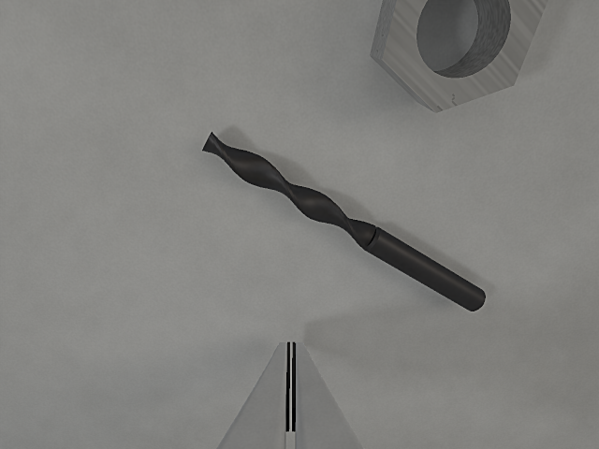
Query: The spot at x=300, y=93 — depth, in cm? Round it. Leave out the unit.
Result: 11
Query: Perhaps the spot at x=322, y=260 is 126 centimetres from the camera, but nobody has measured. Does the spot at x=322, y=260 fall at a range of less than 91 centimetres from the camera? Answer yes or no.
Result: yes
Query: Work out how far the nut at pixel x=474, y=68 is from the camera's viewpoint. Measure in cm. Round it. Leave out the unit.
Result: 9
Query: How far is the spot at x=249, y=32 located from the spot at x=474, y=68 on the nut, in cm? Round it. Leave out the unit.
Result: 6
